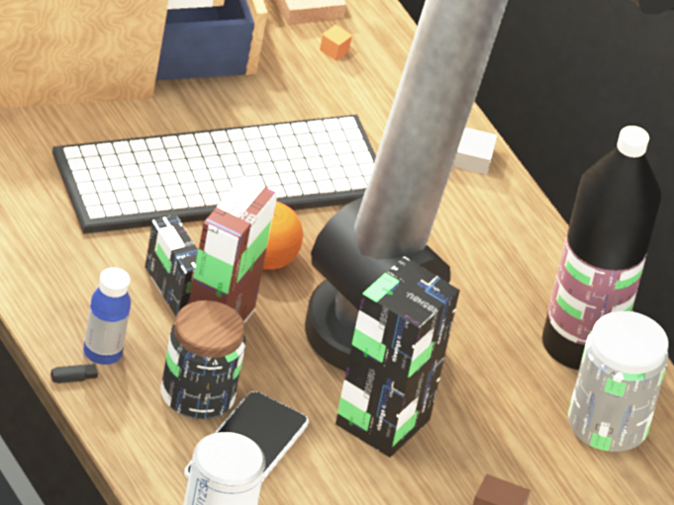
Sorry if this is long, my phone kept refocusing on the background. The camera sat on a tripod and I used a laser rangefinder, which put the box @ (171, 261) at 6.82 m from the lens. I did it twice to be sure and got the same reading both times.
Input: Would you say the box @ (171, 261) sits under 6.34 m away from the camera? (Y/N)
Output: N
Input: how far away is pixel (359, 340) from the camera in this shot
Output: The camera is 6.63 m from pixel (359, 340).
